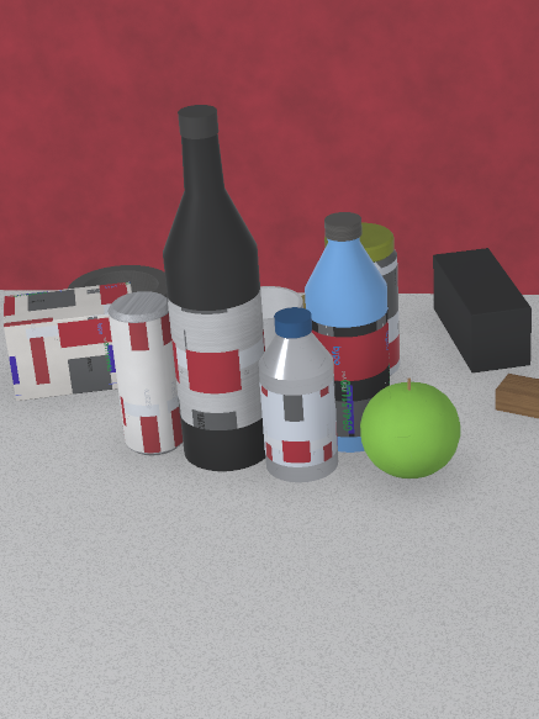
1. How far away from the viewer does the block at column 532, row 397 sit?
Around 135 cm.
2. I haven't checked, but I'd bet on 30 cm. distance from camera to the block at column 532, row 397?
It's 135 cm away.
